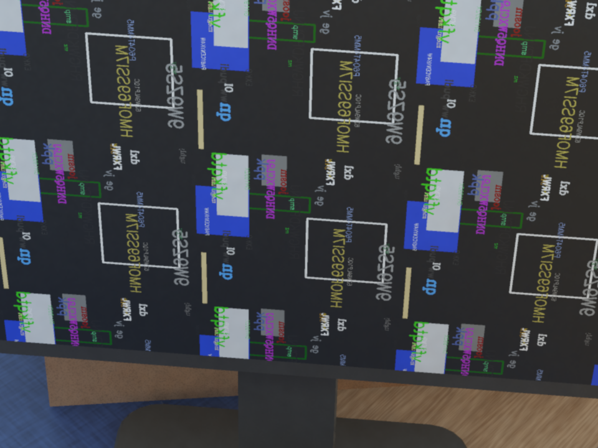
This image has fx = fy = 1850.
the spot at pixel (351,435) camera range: 116 centimetres
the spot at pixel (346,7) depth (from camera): 85 centimetres
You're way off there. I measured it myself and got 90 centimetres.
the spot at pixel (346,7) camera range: 90 centimetres
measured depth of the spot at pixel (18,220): 101 centimetres
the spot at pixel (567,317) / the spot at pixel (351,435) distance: 24 centimetres
